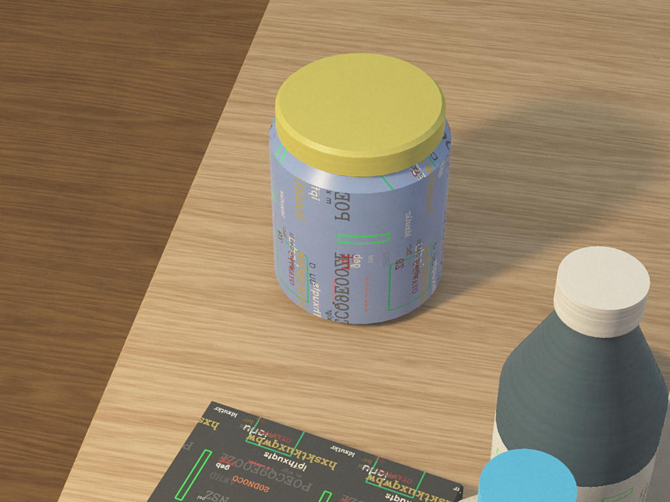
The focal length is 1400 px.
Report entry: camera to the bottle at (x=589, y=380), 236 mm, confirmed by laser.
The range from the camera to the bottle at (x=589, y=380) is 236 mm.
